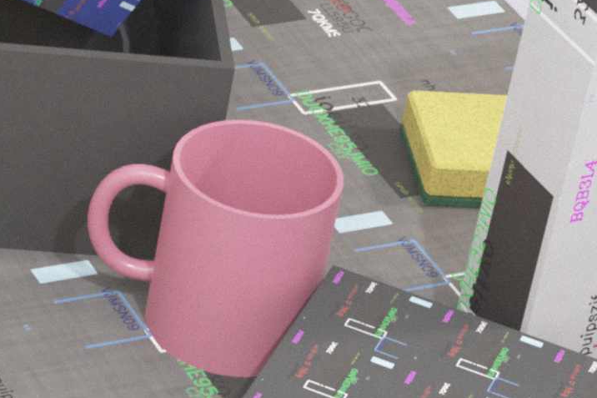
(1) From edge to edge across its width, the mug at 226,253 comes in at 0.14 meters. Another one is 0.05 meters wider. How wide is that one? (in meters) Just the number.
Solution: 0.19
